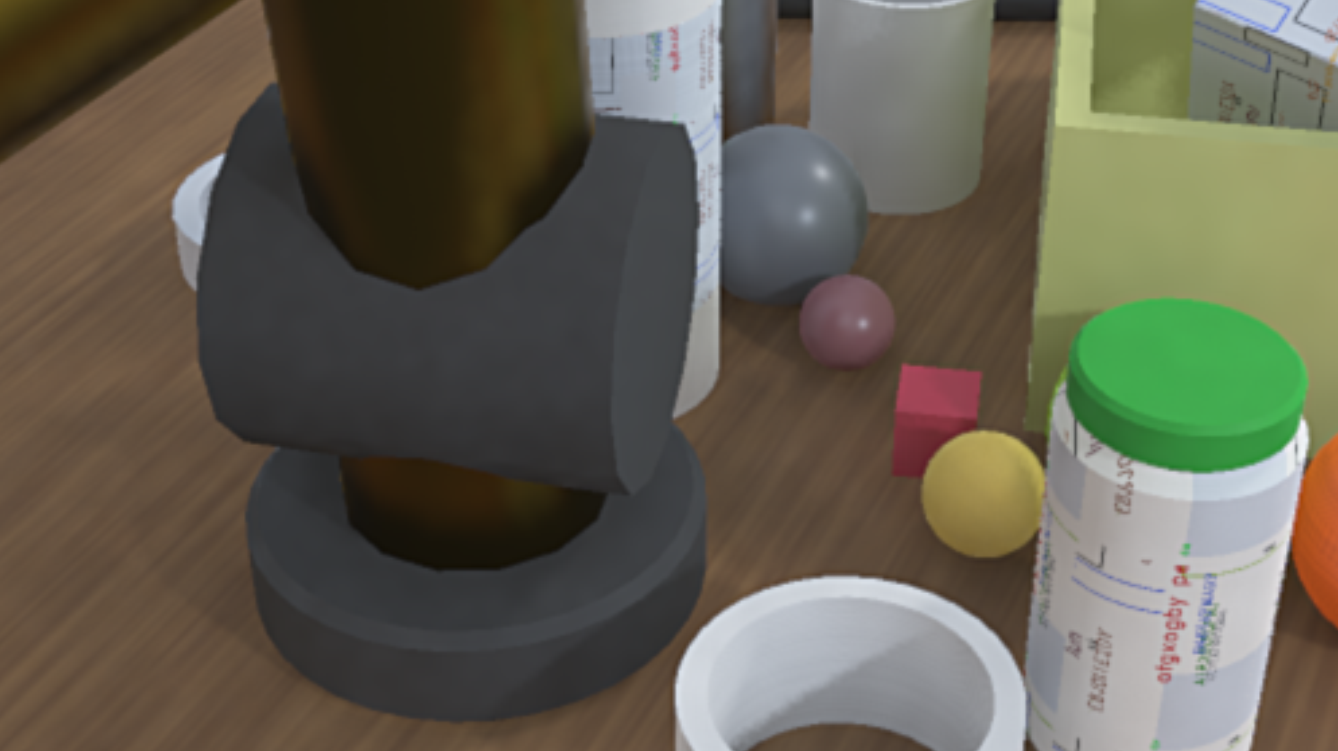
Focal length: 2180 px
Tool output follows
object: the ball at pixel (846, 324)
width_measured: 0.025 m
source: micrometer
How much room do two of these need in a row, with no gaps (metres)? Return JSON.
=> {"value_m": 0.05}
